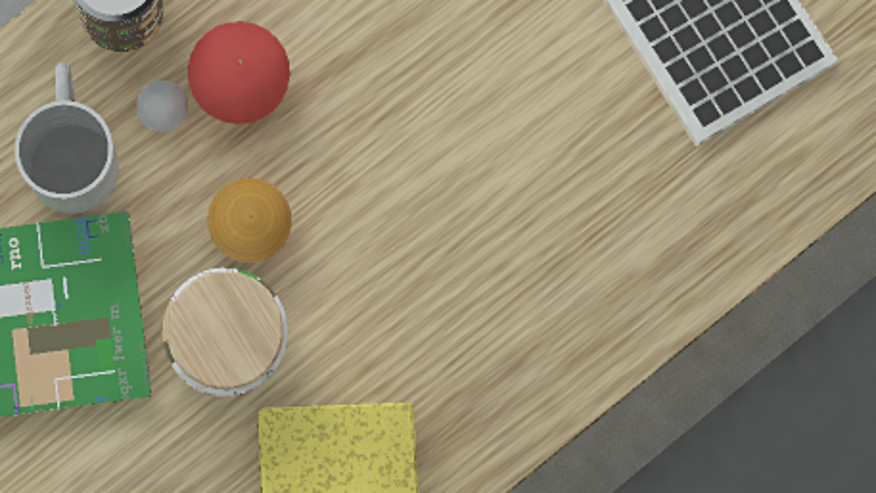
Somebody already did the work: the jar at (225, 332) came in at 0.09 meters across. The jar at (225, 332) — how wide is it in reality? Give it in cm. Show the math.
Actual span = 9.0 cm (from the question)
Answer: 9.0 cm
